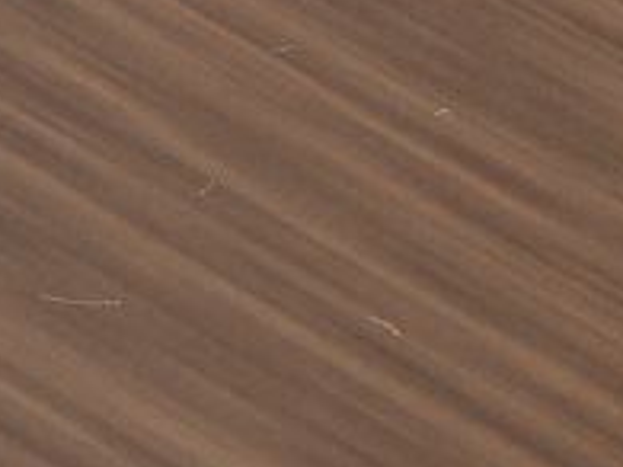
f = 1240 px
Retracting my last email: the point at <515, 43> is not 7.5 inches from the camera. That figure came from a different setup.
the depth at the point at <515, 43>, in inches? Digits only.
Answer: 7.6
